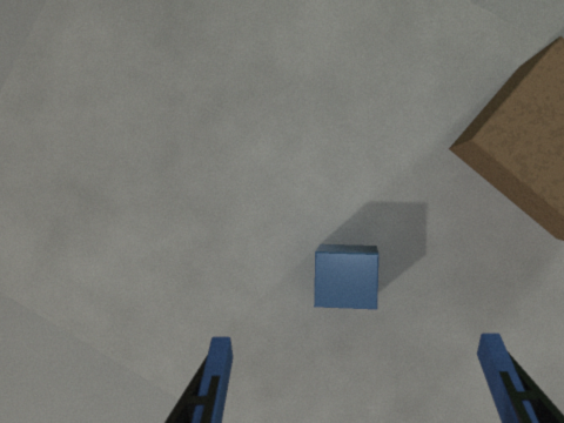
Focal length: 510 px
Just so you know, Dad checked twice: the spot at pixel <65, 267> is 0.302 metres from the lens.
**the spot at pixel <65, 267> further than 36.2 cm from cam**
No.

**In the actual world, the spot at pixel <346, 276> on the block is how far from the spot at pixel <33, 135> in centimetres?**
19.6 cm.

